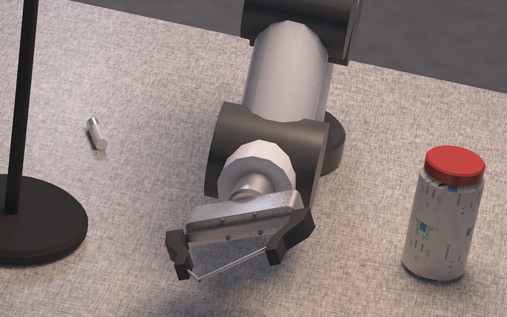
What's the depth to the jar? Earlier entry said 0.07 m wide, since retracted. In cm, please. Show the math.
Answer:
Actual size ≈ 6.8 cm
Edges: (412, 206), (476, 220)
Size in pixels = sqrt((476 - 412)^2 + (220 - 206)^2) = 66 px
Focal length ≈ 2110 px
Depth = focal length * actual size / size in pixels = 2110 * 6.8 / 66 = 217.4 cm
